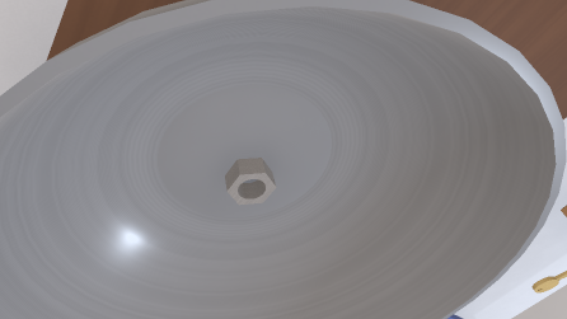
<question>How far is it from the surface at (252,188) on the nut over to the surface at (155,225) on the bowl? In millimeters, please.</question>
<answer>About 50mm</answer>
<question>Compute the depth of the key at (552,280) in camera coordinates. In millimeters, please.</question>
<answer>About 337mm</answer>
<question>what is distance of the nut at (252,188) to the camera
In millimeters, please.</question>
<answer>About 183mm</answer>
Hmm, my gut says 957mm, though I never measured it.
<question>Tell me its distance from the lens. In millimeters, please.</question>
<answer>About 183mm</answer>
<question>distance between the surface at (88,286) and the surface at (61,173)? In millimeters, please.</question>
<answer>About 57mm</answer>
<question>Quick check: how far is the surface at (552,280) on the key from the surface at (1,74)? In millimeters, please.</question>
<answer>About 399mm</answer>
